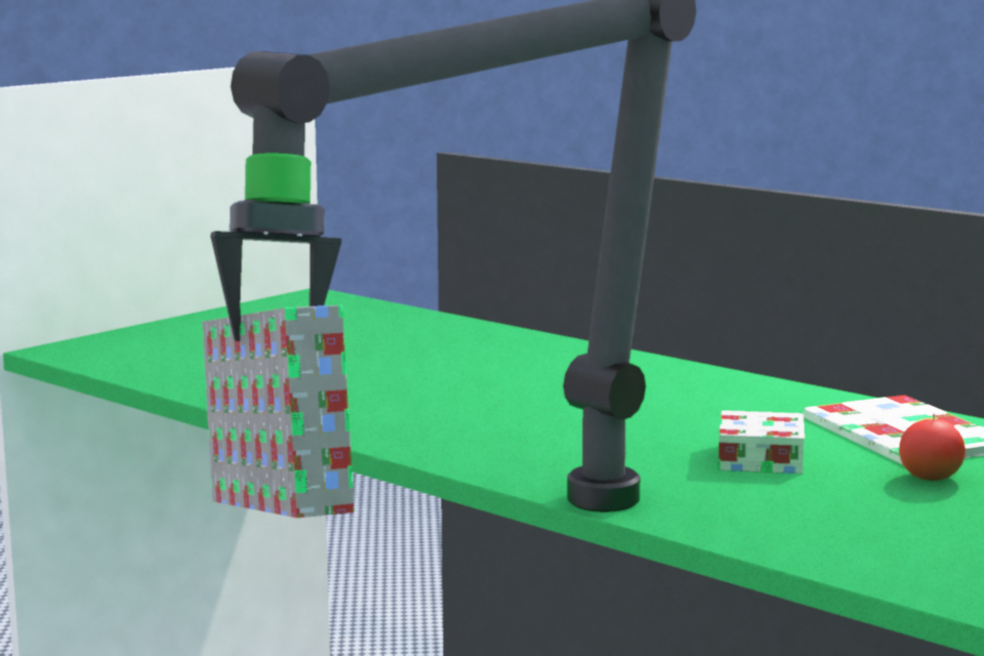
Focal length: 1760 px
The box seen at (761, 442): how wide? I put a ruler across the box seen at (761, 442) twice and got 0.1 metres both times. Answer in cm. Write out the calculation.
Real size = 10.0 cm (your figure)
Answer: 10.0 cm
